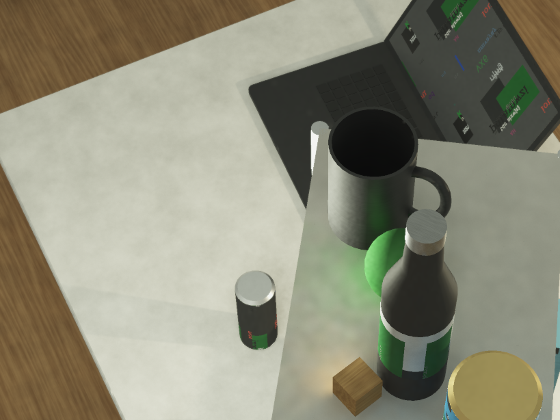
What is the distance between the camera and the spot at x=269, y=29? About 233.8 cm from the camera.
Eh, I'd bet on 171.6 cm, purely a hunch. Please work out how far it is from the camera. It's about 233.8 cm away.
